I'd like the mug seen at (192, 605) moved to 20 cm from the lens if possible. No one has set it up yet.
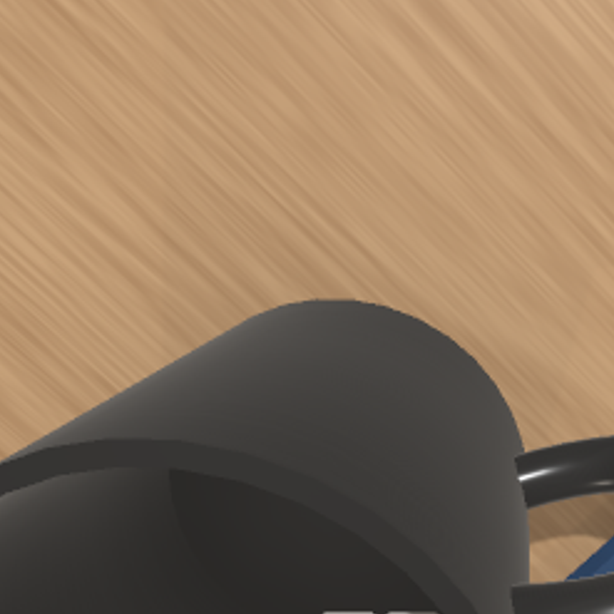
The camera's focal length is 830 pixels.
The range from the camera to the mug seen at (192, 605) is 16.7 cm.
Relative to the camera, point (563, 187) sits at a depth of 15.2 cm.
